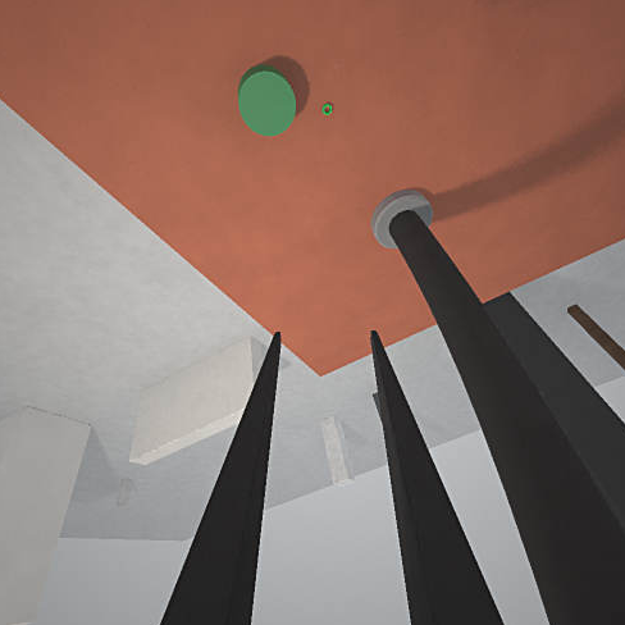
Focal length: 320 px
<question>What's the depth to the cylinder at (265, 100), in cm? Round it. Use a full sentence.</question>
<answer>In camera coordinates, the cylinder at (265, 100) has a depth of 31 centimeters.</answer>
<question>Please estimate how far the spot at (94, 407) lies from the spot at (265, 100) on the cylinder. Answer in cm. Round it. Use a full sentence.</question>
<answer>Measured point to point, the spot at (265, 100) on the cylinder and the spot at (94, 407) are 233 centimeters apart.</answer>
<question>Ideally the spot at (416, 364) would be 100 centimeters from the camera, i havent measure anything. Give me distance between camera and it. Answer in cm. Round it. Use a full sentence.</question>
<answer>Measured from the camera, the spot at (416, 364) is 243 centimeters away.</answer>
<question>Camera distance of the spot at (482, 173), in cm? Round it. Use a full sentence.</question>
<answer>The depth of the spot at (482, 173) is 44 centimeters.</answer>
